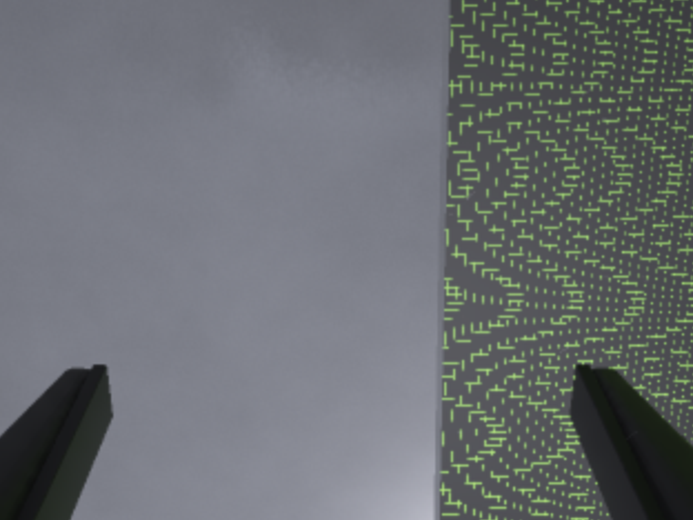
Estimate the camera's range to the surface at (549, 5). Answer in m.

roughly 1.025 meters

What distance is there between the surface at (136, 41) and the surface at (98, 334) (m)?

roughly 0.088 meters

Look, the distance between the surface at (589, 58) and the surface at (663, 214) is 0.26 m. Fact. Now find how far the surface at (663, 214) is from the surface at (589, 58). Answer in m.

0.26 meters

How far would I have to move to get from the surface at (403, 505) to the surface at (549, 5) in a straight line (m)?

roughly 0.937 meters

